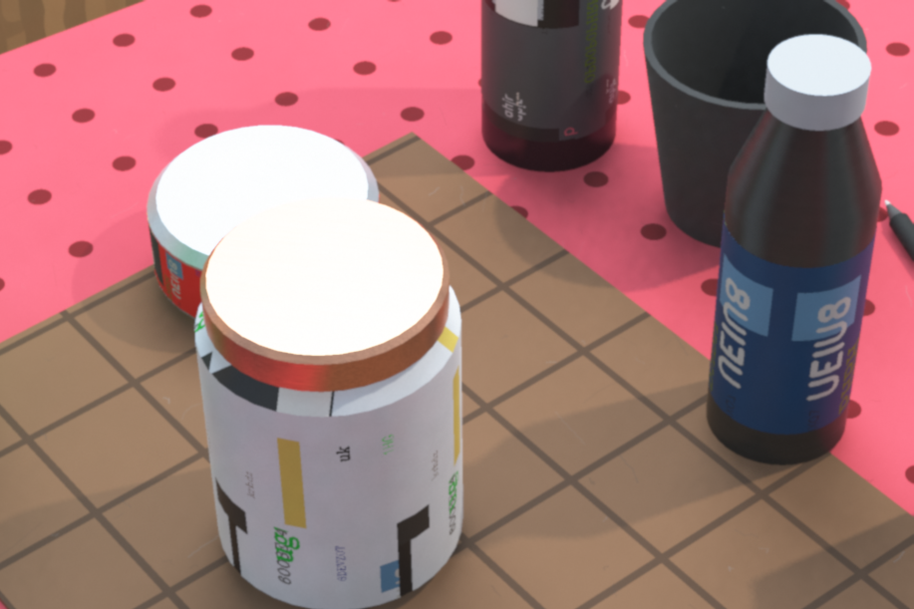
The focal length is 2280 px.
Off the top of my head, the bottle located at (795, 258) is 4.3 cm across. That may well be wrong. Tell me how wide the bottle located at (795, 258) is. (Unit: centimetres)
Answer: 4.6 cm
